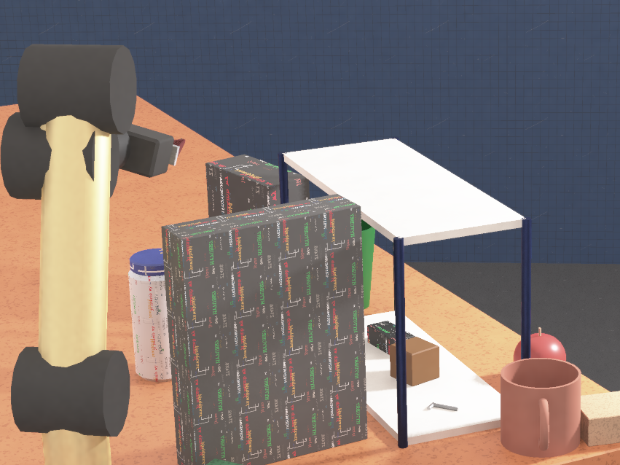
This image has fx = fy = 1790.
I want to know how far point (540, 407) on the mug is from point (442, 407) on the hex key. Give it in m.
0.18
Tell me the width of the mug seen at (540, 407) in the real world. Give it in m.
0.09
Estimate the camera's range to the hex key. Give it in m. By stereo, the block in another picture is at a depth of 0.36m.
2.07
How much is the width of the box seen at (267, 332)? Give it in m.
0.22
